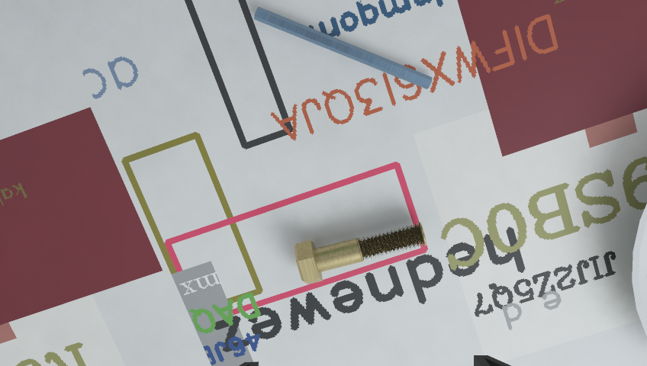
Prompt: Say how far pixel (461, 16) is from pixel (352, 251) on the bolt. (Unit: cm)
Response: 11.8 centimetres.

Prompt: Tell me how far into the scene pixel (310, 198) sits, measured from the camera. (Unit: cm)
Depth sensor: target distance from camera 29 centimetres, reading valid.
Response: 29 centimetres.

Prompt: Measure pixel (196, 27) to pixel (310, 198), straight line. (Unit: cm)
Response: 9.5 centimetres.

